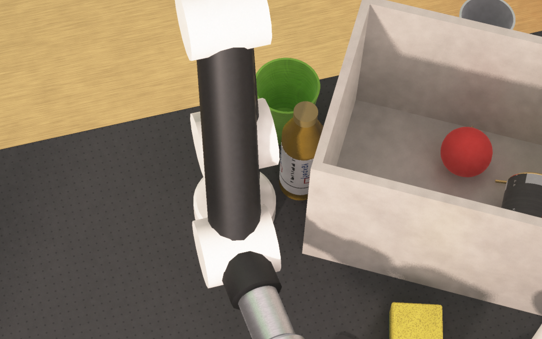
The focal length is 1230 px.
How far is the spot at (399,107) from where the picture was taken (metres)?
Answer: That's 1.7 m.
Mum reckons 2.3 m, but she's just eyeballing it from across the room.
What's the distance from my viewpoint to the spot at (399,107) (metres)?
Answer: 1.7 m.
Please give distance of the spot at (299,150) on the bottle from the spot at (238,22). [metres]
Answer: About 0.3 m.
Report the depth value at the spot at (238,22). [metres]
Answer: 1.3 m.
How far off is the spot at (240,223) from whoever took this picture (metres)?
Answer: The depth is 1.4 m.
